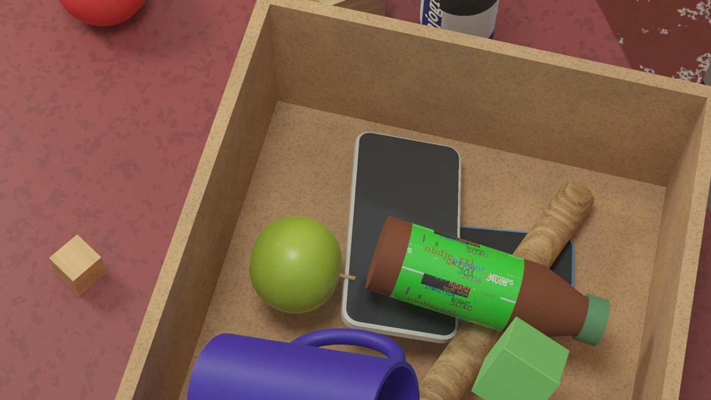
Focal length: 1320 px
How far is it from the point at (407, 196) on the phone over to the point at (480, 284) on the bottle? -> About 4.6 inches
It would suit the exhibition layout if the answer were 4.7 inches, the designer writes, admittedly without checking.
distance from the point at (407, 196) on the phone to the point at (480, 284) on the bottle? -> About 4.6 inches
